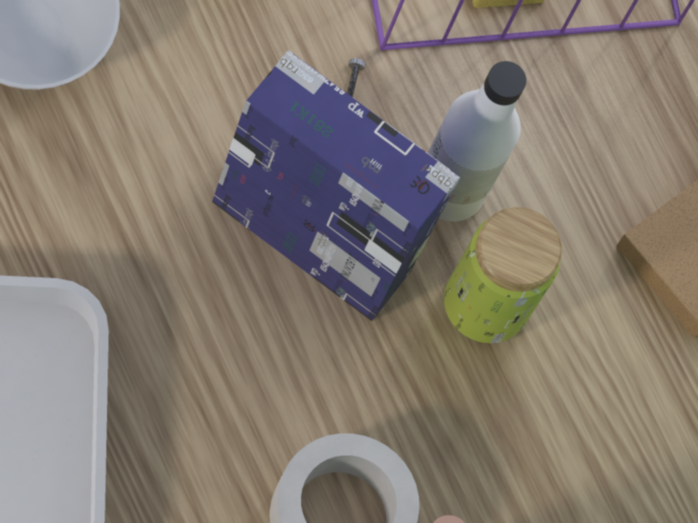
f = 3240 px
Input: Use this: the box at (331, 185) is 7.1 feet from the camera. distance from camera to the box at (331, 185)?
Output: 7.1 feet
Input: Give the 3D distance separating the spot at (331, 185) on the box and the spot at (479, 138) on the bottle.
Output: 0.4 feet
